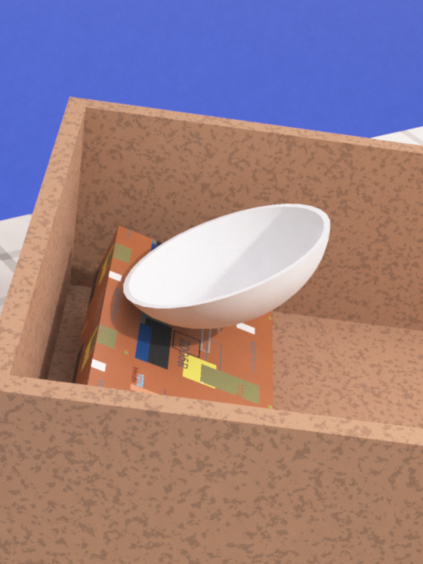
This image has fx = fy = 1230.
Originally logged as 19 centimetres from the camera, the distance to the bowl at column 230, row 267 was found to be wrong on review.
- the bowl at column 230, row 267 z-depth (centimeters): 65.8
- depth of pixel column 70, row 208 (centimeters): 66
